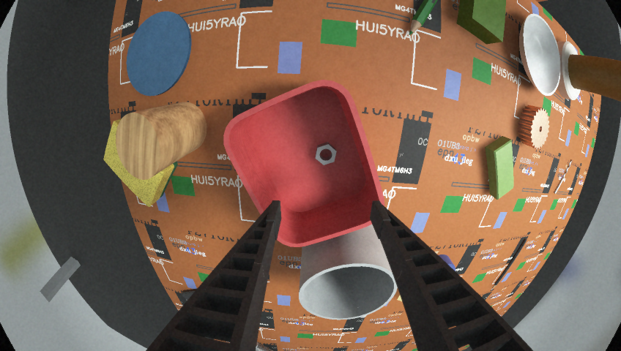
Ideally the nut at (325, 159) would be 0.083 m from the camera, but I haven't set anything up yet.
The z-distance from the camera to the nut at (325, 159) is 0.181 m.
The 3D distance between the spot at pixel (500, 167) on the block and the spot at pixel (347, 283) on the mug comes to 0.214 m.
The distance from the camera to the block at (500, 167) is 0.168 m.
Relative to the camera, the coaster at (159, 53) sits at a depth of 0.145 m.
